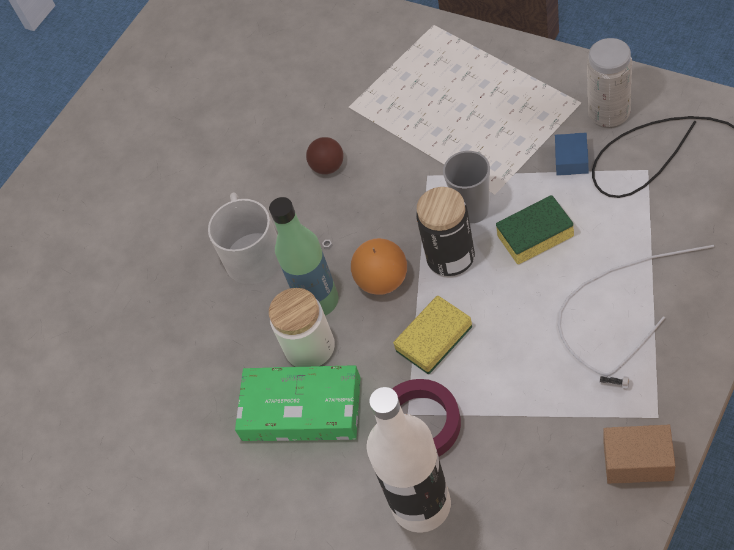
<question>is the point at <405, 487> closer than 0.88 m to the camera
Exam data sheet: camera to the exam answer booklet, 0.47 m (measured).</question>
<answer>Nope</answer>
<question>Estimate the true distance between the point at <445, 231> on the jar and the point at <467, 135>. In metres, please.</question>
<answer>0.28</answer>
